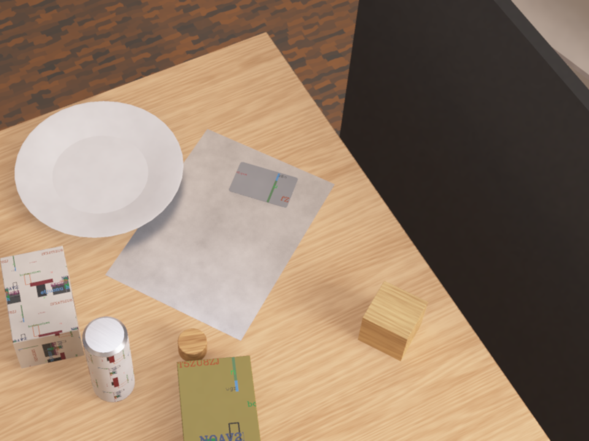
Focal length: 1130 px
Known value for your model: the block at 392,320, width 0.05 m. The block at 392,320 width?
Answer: The answer is 0.05 m.
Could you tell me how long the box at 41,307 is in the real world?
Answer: 0.11 m end to end.
